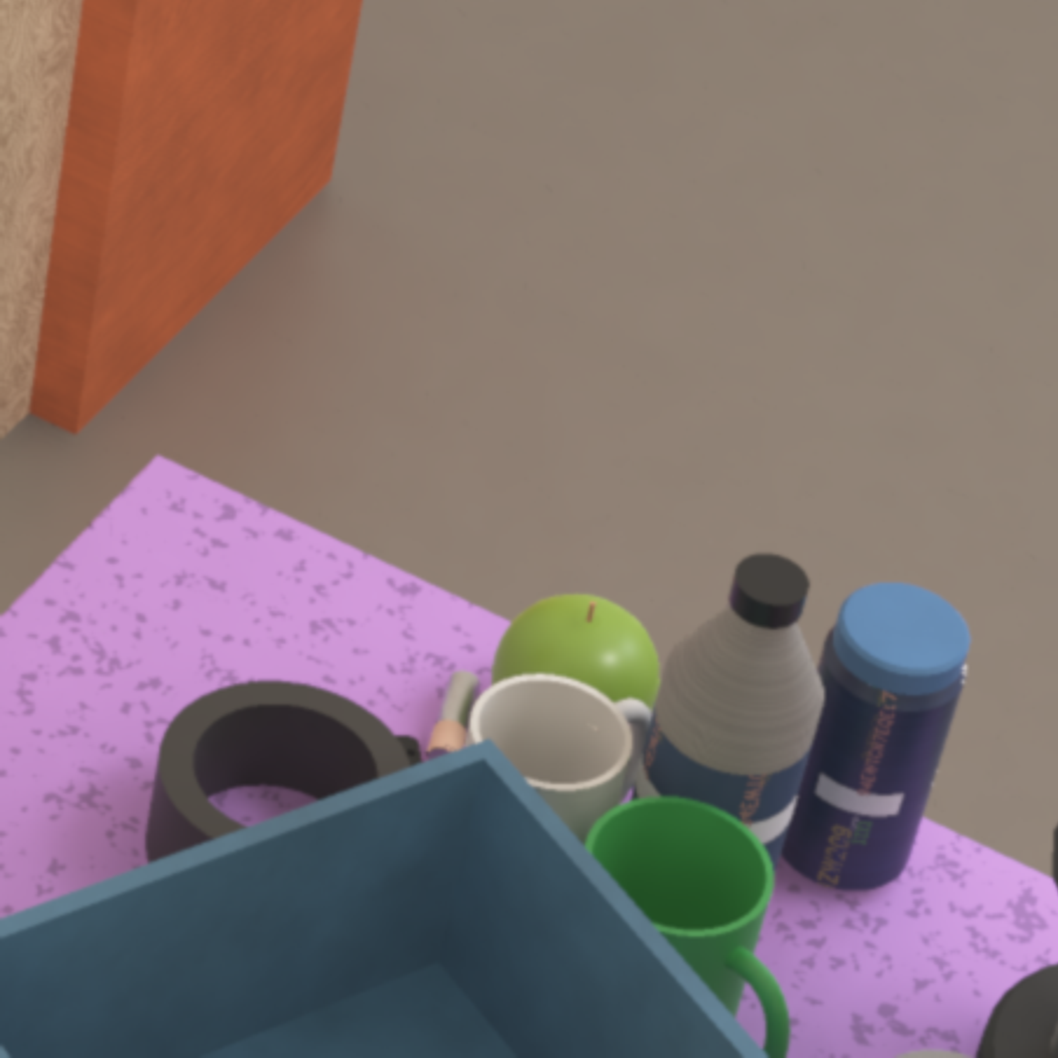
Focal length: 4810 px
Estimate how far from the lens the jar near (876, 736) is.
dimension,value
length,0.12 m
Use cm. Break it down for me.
Actual size ≈ 12.0 cm (as stated)
Opposite edges: (837, 887), (913, 585)
Size in pixels = √((913 − 837)² + (887 − 585)²) = 311 px
Distance from the camera = focal length × actual size ÷ size in pixels = 4810 × 12.0 ÷ 311 = 185.6 cm
